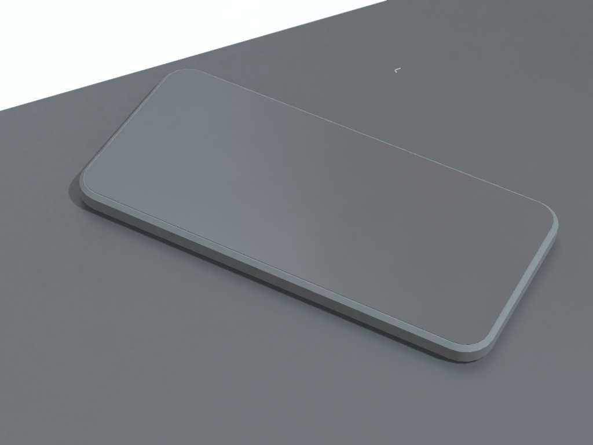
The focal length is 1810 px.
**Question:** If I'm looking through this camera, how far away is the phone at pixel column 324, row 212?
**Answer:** About 25.3 inches

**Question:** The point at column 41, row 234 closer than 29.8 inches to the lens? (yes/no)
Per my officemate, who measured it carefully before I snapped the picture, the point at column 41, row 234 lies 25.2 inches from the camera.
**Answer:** Yes

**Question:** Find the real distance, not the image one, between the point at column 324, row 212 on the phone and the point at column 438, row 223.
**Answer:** About 1.6 inches

